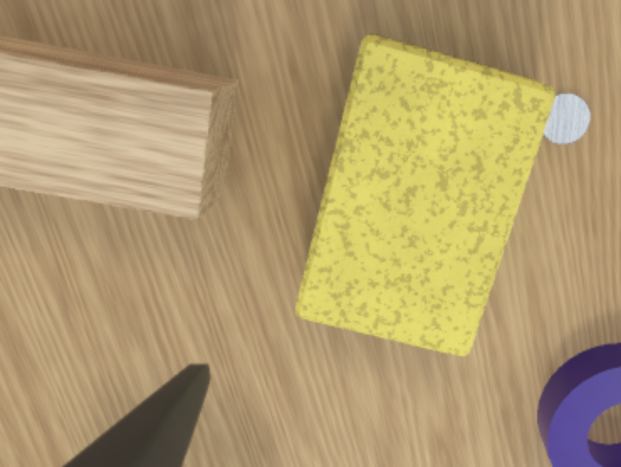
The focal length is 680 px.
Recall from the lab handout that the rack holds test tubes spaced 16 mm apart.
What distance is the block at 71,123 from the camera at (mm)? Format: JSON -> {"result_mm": 219}
